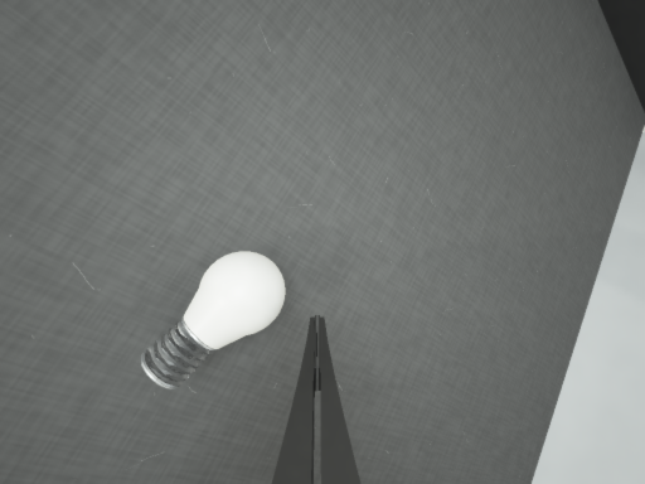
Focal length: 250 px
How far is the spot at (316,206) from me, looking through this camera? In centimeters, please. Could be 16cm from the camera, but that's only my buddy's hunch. 18.7
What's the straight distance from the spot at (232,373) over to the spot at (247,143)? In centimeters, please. 15.3
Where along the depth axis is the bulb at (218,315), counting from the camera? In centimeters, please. 12.2
